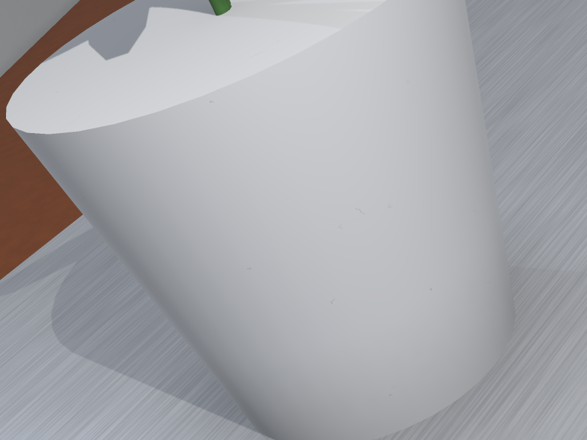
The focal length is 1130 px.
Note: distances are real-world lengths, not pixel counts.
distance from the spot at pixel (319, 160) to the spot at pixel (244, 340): 6.2 centimeters
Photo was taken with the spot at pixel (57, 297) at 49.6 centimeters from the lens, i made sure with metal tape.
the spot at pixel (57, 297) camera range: 49.6 centimeters
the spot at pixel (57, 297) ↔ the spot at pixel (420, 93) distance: 26.3 centimeters
